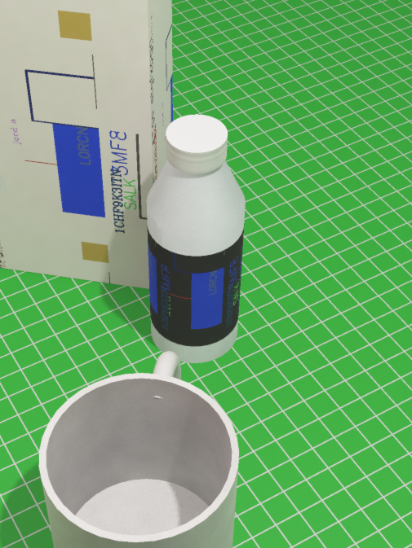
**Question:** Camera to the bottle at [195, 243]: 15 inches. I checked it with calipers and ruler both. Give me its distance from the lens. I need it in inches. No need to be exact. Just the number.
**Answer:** 15

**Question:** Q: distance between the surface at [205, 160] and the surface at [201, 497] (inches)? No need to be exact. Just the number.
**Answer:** 5

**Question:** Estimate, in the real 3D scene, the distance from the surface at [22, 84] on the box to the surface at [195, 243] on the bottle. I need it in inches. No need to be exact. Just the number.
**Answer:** 4

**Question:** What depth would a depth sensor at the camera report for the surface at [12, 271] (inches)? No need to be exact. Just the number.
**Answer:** 18

